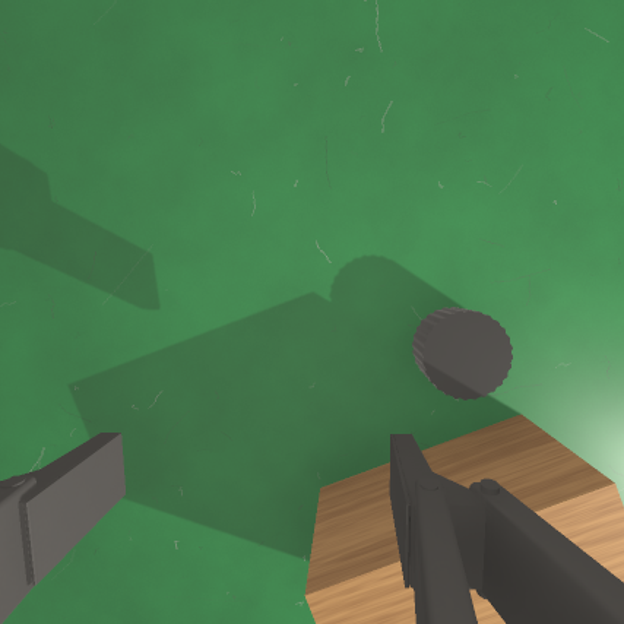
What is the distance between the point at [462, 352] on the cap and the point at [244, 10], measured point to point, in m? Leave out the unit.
0.199
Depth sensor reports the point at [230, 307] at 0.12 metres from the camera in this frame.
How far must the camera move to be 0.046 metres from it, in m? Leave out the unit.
0.074
